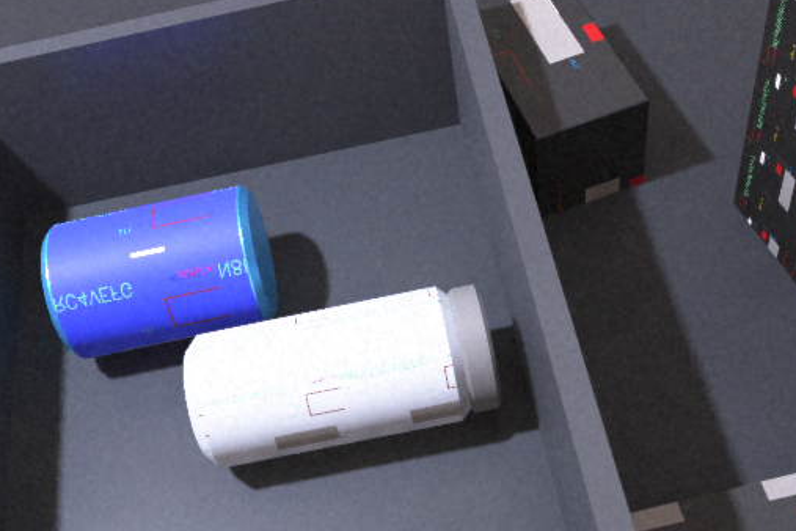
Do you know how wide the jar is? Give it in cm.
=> ~6.4 centimetres
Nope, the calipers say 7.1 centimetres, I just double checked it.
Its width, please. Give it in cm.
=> 7.1 centimetres
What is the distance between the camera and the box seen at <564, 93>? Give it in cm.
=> ~63.6 centimetres
